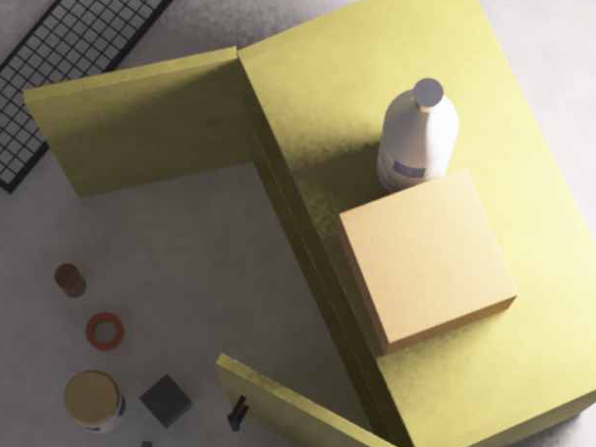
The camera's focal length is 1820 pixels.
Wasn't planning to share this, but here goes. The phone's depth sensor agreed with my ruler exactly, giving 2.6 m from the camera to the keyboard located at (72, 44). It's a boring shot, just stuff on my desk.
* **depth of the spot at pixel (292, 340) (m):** 2.53
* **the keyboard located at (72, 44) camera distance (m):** 2.6
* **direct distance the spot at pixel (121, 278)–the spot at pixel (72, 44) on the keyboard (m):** 0.34
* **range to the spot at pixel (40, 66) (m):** 2.59
